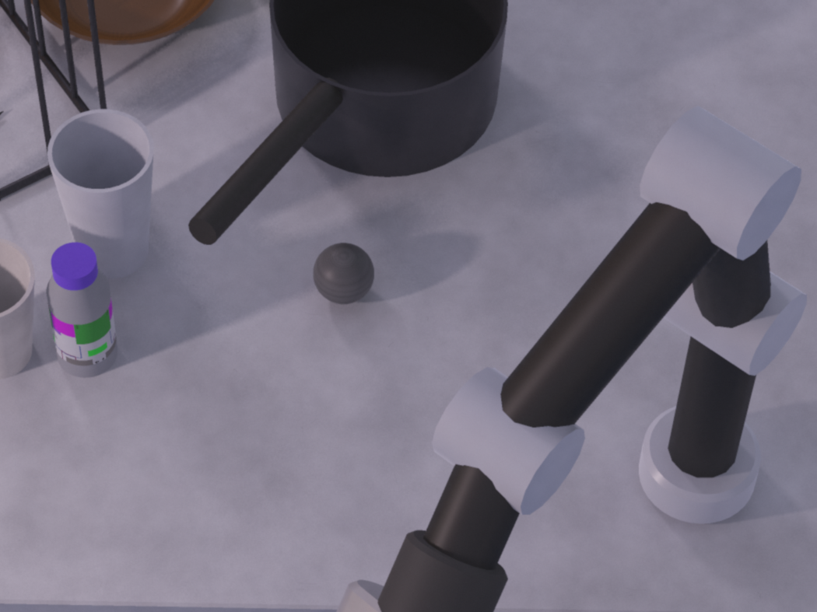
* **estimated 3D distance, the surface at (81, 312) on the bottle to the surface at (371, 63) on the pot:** 0.35 m
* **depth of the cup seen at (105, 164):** 1.76 m
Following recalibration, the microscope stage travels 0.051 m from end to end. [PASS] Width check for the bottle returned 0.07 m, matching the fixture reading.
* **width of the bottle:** 0.07 m
